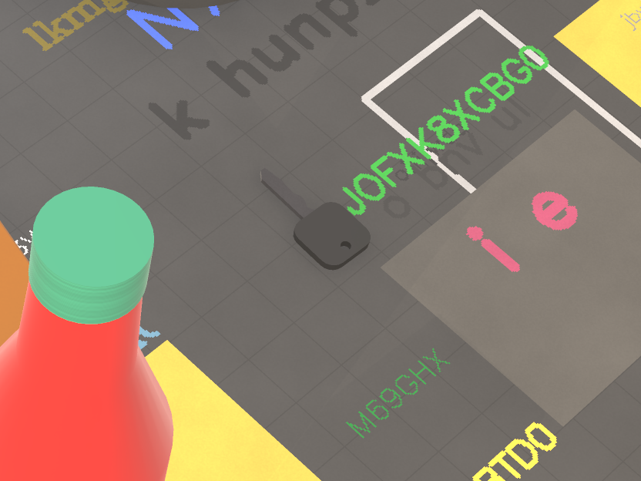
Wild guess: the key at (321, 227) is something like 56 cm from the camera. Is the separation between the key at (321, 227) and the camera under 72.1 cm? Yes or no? no
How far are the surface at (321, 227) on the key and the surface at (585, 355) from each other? 10.6 cm
